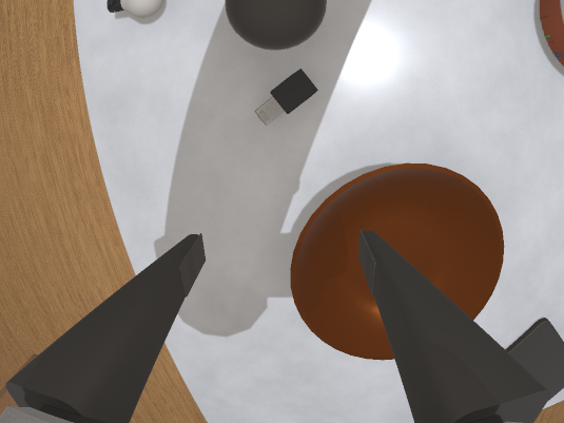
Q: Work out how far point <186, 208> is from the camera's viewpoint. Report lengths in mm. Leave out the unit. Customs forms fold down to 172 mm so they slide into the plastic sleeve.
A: 235
